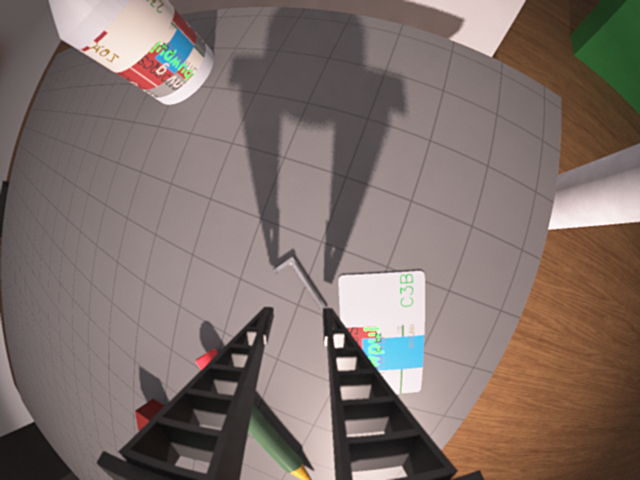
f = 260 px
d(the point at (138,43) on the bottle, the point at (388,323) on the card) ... 24.9 centimeters
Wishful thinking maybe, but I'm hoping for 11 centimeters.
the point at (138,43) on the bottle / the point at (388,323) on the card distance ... 24.9 centimeters
